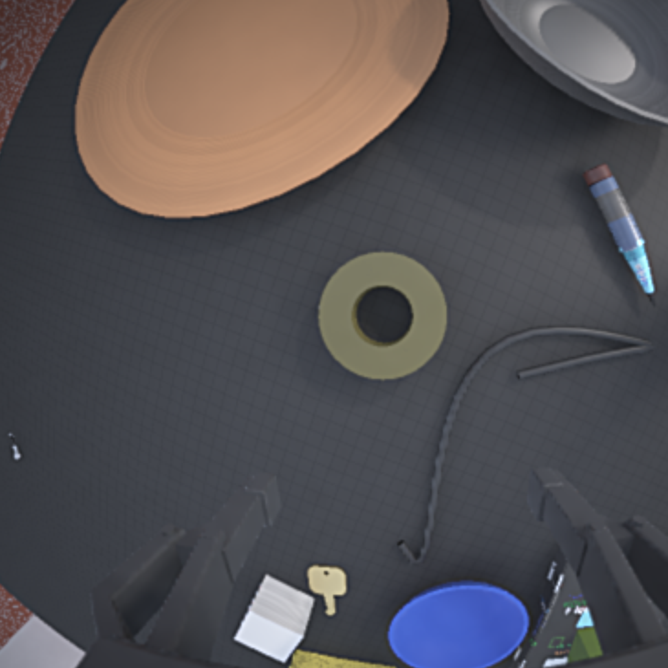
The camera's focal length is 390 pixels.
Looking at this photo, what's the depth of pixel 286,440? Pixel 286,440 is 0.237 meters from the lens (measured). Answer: 0.237 meters
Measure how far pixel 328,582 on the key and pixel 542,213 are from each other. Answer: 0.284 meters
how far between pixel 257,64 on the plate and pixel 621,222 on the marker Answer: 0.244 meters
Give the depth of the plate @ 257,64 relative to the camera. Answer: 0.216 meters
